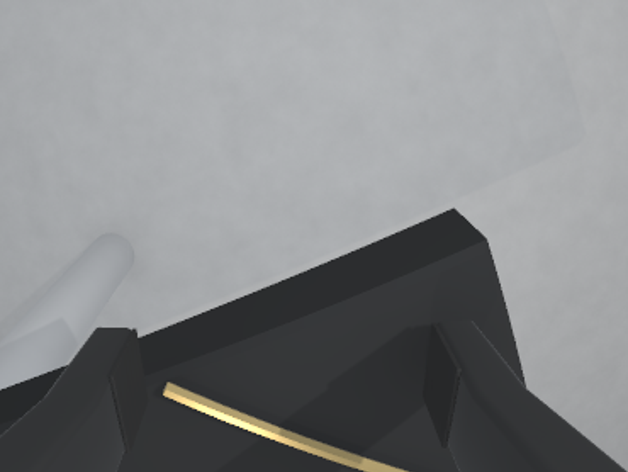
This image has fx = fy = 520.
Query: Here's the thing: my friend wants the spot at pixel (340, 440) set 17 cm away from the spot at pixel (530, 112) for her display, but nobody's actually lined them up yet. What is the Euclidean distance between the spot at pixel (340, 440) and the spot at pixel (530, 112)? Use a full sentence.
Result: The straight-line distance between the spot at pixel (340, 440) and the spot at pixel (530, 112) is 94.8 cm.
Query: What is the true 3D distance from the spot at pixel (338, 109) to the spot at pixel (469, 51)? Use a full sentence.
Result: The 3D distance between the spot at pixel (338, 109) and the spot at pixel (469, 51) comes to 26.7 cm.
